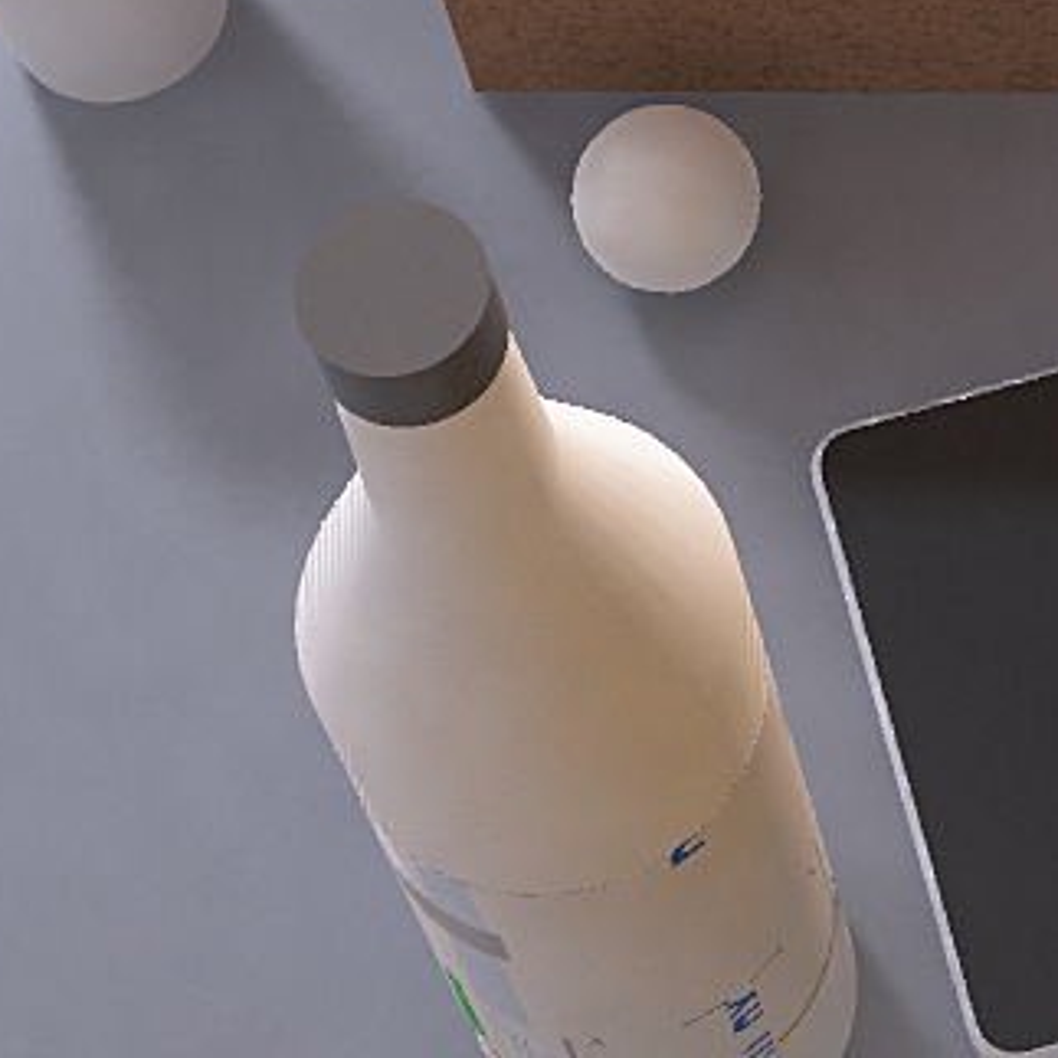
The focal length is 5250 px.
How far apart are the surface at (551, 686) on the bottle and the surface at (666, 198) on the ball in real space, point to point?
253 mm

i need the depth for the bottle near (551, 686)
850 mm

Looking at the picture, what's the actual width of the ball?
38 mm

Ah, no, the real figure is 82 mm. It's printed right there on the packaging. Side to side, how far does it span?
82 mm

